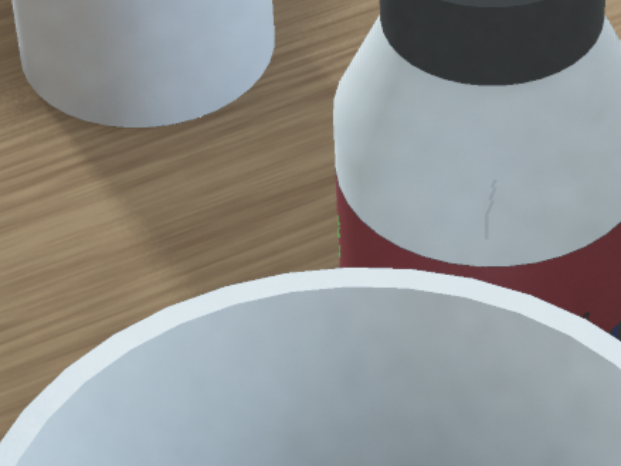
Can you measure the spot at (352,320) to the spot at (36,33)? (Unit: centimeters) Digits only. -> 18.1
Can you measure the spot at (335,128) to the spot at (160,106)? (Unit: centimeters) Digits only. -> 10.4
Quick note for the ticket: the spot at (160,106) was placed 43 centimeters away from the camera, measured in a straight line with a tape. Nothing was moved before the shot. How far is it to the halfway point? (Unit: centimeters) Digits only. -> 21.5
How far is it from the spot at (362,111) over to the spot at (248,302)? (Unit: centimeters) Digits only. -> 6.7
